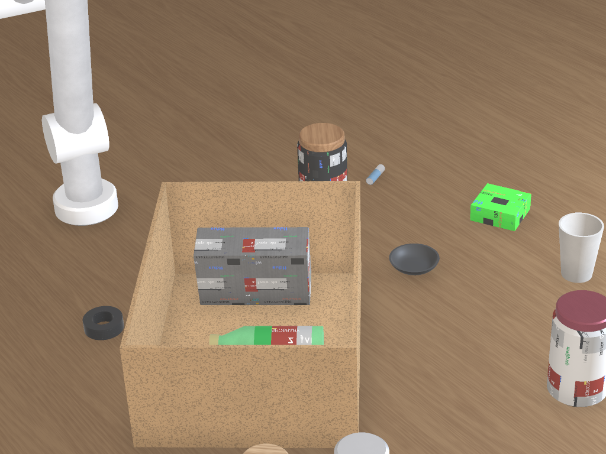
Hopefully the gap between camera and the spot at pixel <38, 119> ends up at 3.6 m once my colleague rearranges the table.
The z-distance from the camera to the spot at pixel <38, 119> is 2.6 m.
